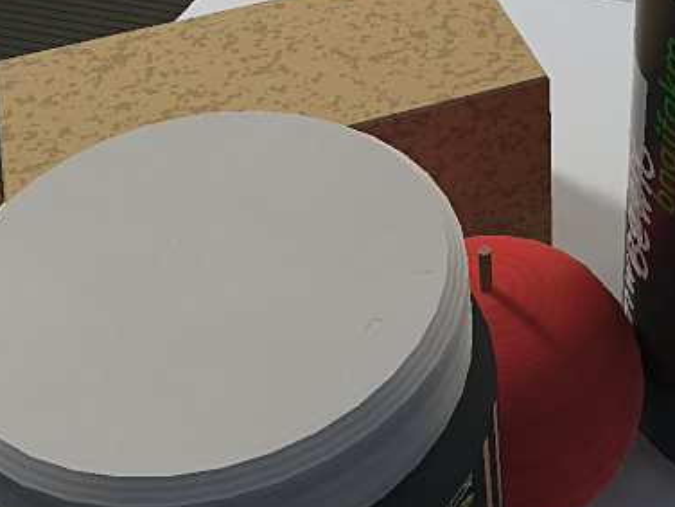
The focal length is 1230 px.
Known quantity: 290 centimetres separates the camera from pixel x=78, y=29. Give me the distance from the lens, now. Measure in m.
2.9m
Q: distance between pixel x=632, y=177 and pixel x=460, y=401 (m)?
Roughly 0.124m
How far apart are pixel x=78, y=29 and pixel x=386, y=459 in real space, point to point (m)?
Roughly 2.869m
